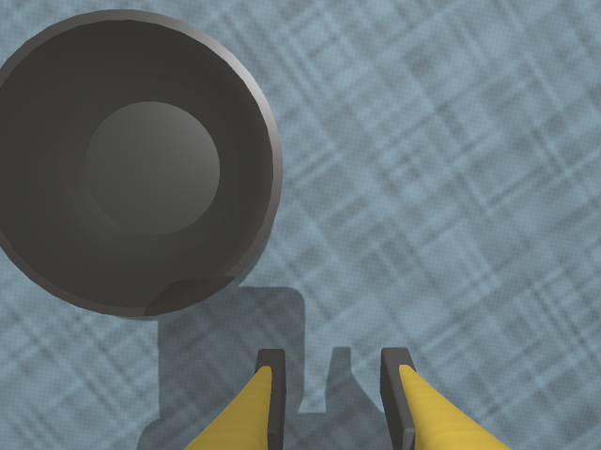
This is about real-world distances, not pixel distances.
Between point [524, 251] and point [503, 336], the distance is 35 mm.
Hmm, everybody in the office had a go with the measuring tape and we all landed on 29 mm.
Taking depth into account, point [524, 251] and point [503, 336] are 29 mm apart.
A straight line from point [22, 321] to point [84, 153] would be 57 mm long.
